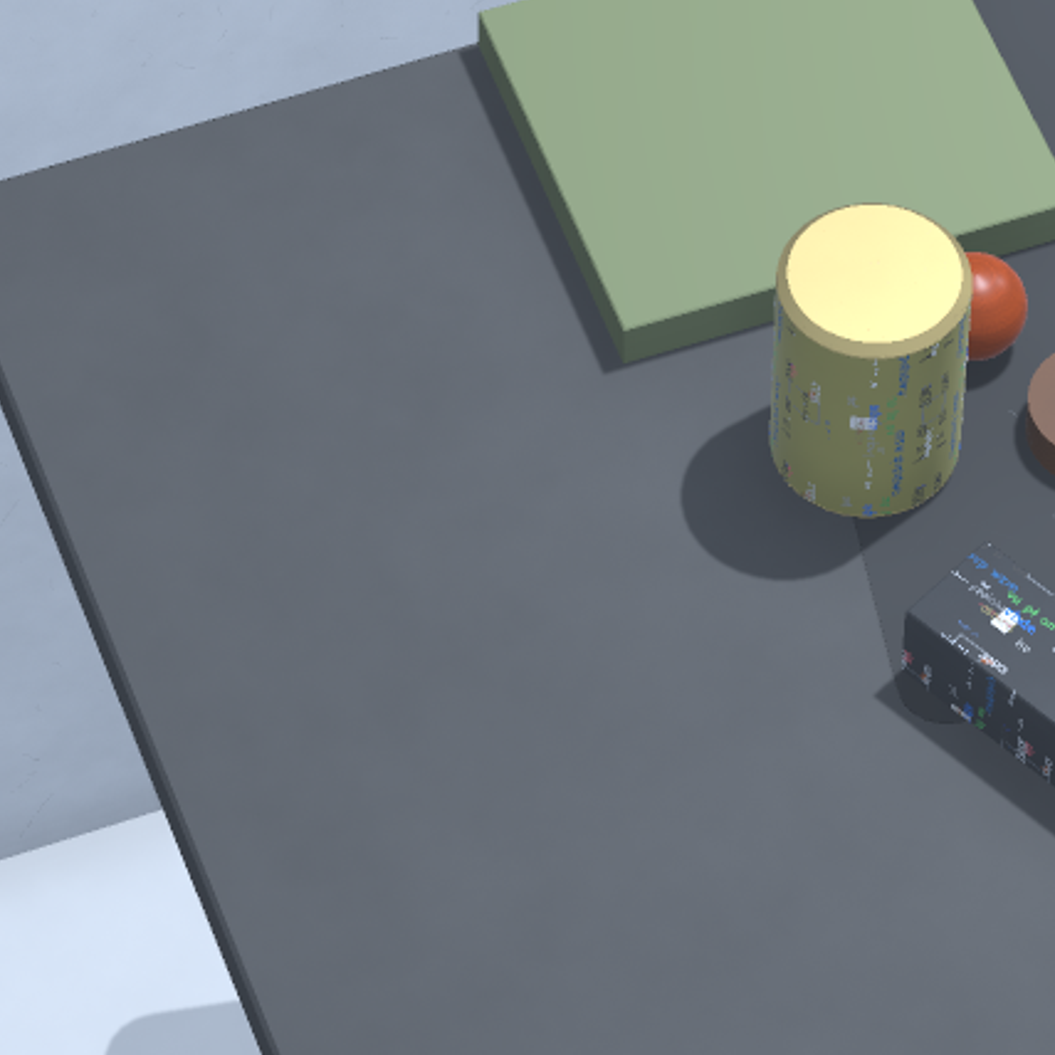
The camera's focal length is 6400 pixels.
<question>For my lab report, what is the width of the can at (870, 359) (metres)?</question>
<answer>About 0.07 m.</answer>
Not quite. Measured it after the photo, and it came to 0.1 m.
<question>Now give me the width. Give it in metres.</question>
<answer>0.1 m.</answer>
